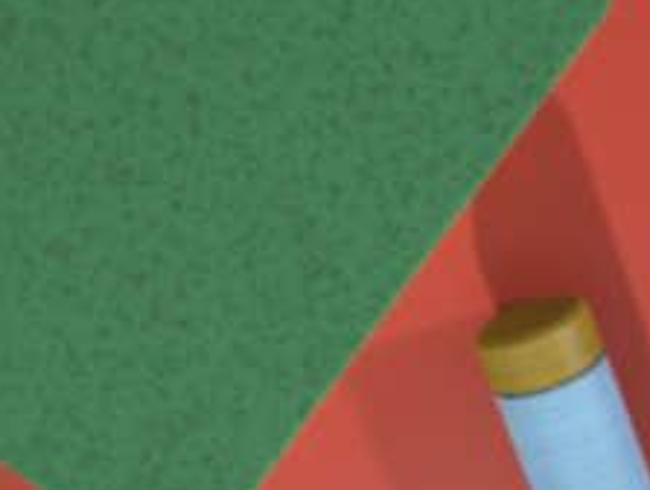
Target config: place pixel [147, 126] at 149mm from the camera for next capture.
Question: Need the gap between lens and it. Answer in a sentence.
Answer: Along the camera's viewing axis, pixel [147, 126] is 202mm out.

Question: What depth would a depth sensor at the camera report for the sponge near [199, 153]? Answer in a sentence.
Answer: The sponge near [199, 153] is at a depth of 202mm.

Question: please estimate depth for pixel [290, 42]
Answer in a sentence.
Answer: The distance from the camera to pixel [290, 42] is 197mm.

